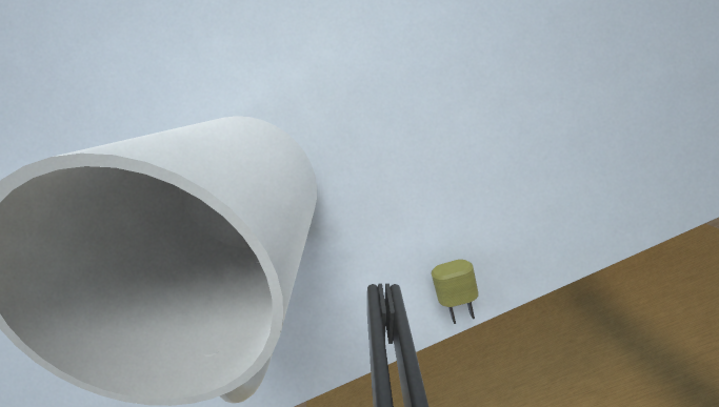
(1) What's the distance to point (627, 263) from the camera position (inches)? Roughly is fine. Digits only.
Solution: 24
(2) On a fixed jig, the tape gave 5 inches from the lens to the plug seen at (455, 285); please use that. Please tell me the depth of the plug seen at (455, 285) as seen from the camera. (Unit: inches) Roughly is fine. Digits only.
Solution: 5
